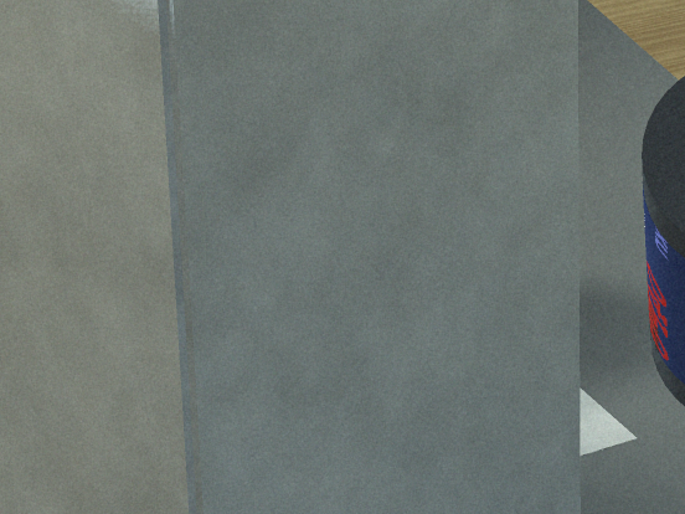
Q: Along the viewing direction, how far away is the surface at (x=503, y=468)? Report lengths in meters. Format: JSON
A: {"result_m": 1.51}
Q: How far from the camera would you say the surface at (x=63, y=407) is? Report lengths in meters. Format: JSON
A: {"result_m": 1.45}
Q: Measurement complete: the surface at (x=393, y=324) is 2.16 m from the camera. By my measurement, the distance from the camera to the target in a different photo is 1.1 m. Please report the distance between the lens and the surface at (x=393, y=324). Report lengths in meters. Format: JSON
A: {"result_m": 2.16}
